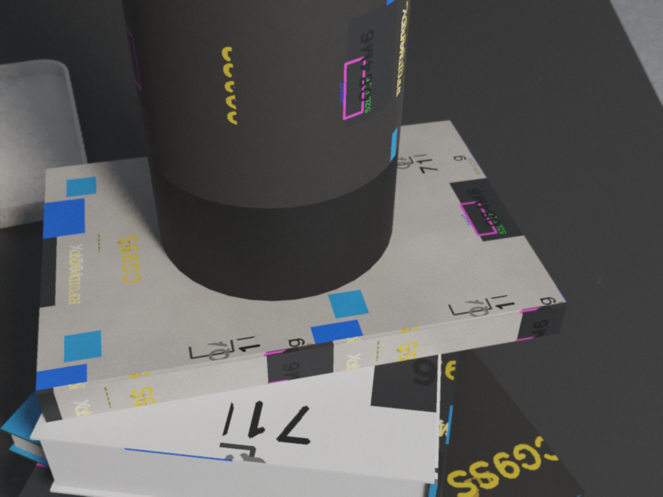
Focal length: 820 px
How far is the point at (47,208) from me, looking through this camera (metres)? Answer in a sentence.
It's about 0.316 m away.

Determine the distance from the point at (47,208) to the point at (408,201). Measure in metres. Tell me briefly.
Just about 0.14 m.

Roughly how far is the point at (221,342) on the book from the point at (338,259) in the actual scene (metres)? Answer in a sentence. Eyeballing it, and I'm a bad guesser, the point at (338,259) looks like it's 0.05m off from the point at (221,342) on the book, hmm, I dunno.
I'd say 0.048 m.

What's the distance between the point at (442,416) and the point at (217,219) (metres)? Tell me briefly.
About 0.121 m.

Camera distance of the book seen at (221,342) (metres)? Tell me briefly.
Roughly 0.264 m.

